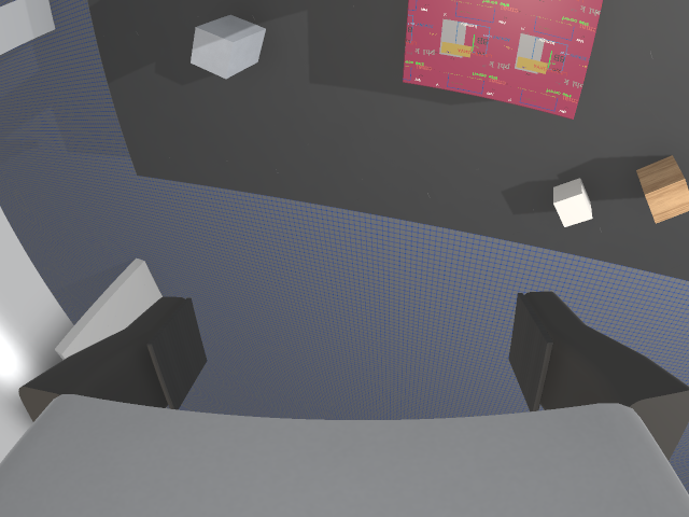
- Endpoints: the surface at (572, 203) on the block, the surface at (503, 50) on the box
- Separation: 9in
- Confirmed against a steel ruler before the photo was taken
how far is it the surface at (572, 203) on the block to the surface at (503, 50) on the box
9in

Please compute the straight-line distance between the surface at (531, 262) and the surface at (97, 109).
~110in

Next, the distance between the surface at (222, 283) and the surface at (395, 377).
~57in

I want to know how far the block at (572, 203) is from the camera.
~19.1in

